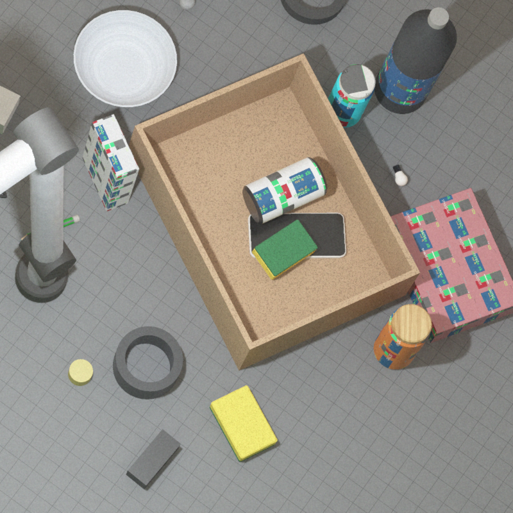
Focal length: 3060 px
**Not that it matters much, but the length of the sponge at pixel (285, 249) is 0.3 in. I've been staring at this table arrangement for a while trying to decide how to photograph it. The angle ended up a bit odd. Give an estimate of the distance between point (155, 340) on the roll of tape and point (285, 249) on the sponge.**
0.8 feet.

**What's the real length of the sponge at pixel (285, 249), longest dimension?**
0.3 in can't be right. It looks like about 0.3 feet.

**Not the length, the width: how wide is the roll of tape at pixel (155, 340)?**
0.3 feet.

